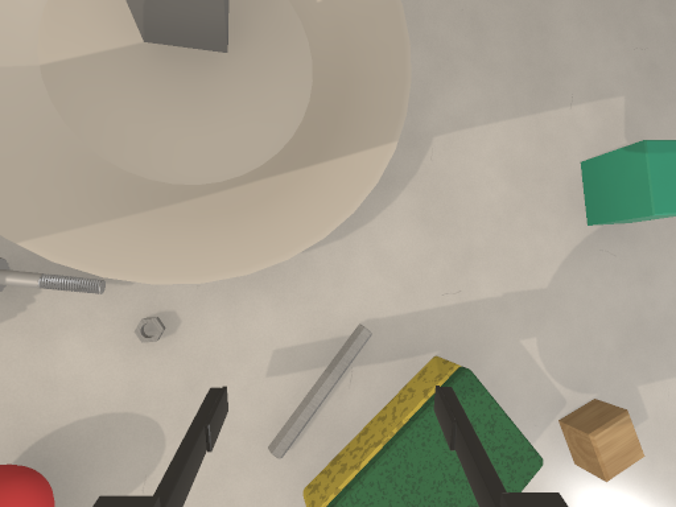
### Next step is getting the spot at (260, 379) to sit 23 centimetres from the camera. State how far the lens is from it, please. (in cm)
17.2cm

